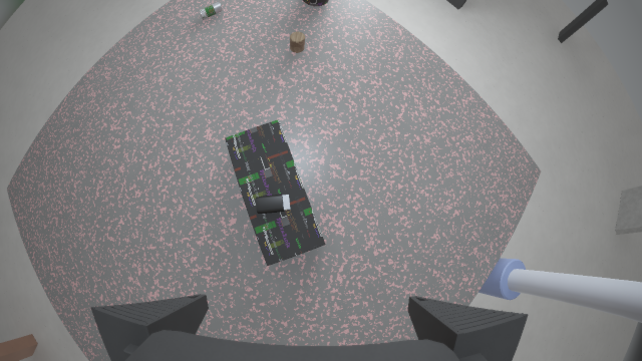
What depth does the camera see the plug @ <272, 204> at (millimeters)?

352

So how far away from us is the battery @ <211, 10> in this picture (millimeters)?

473

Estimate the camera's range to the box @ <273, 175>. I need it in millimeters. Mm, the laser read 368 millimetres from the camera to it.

368

